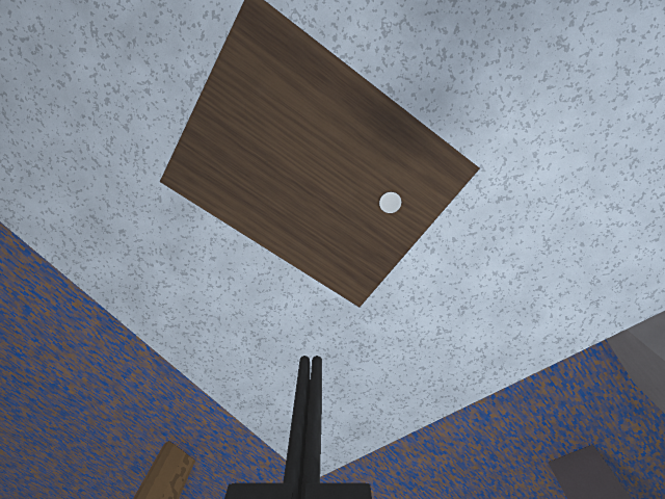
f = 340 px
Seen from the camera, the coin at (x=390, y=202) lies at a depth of 39 cm.
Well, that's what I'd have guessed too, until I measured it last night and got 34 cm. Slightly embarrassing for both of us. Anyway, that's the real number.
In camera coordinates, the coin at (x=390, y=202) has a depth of 34 cm.
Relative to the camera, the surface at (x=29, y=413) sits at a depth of 159 cm.
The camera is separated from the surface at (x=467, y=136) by 31 cm.
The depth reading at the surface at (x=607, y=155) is 31 cm.
